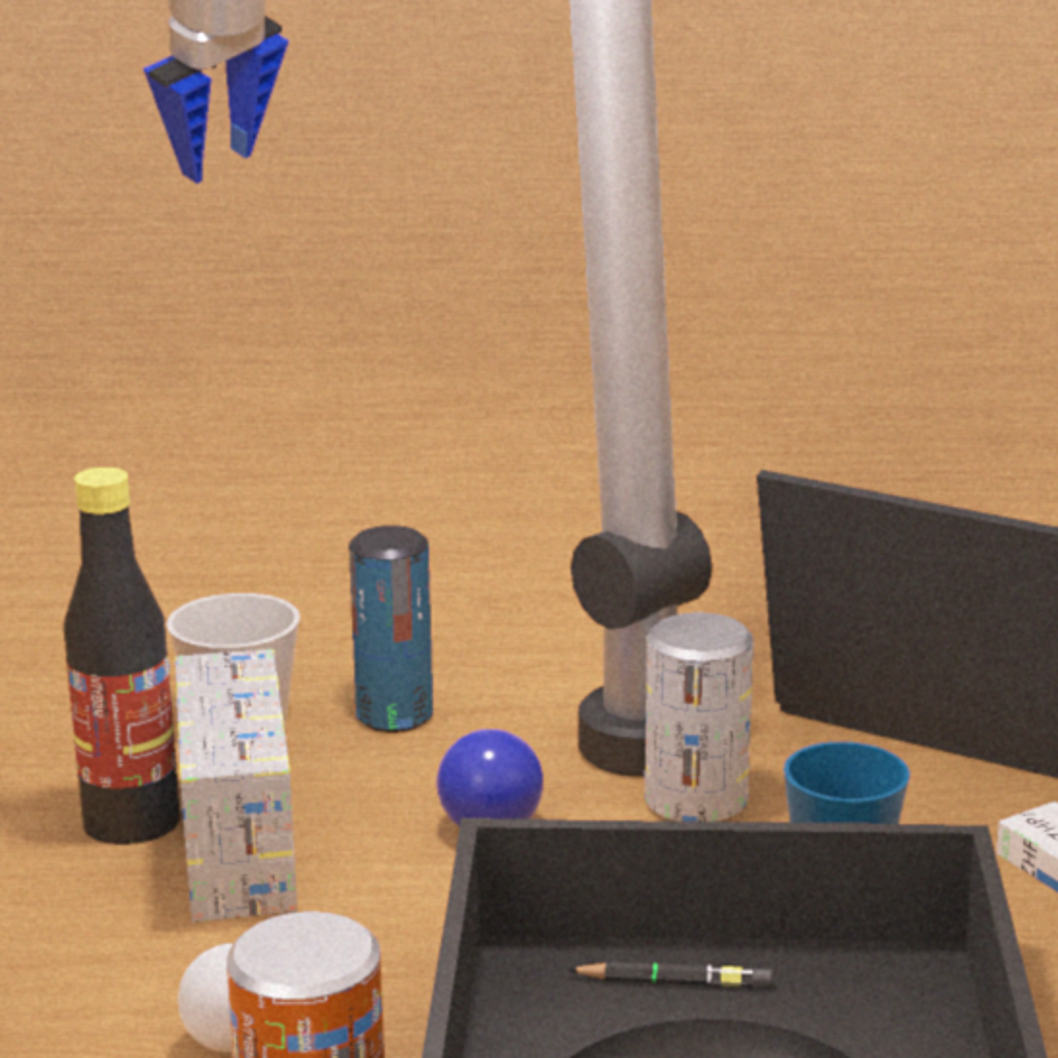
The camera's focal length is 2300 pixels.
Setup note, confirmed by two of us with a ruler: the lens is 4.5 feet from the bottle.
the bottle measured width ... 0.2 feet
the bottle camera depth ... 4.5 feet
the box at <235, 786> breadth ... 0.2 feet
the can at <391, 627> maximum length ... 0.5 feet
